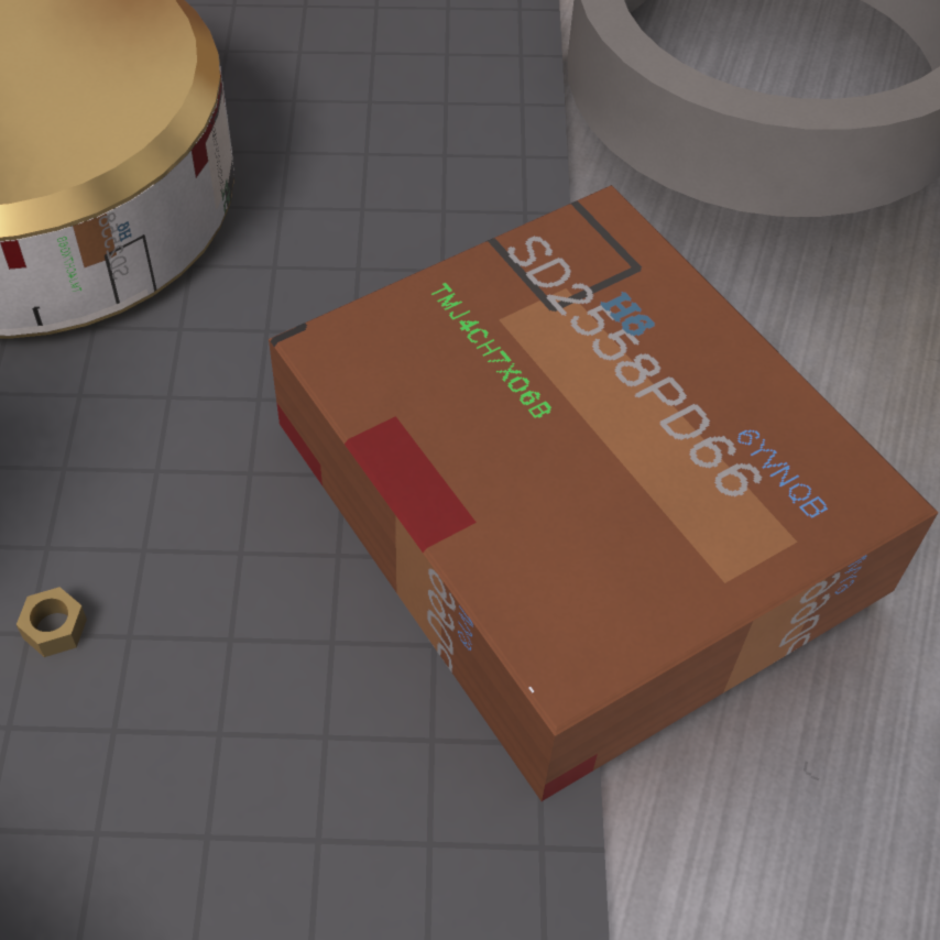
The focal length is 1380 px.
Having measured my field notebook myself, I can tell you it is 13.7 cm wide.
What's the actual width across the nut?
1.1 cm

